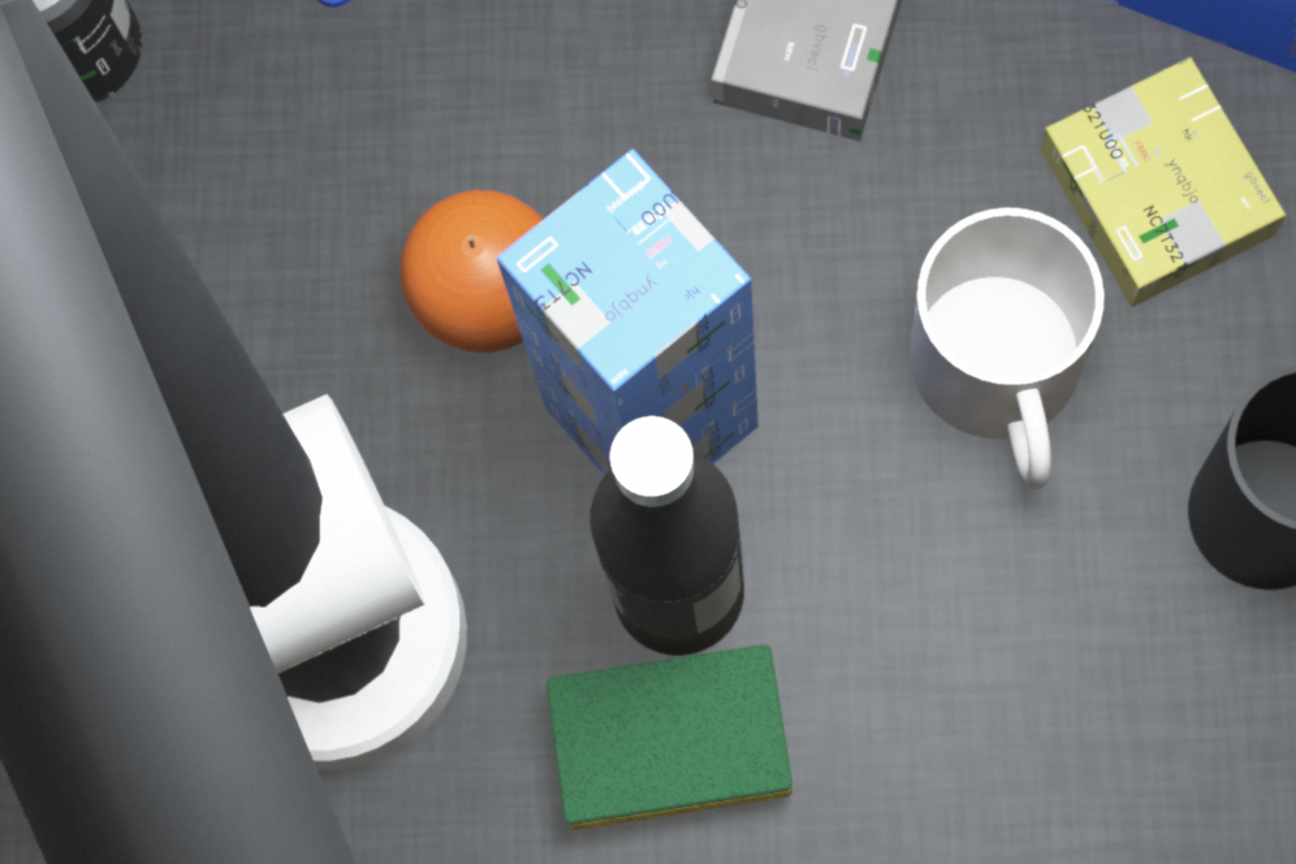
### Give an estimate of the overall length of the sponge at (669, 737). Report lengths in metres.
0.1 m

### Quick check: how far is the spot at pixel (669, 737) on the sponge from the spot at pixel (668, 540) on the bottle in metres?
0.154 m

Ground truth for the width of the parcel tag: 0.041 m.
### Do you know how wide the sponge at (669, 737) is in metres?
0.068 m

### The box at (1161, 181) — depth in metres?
1.19 m

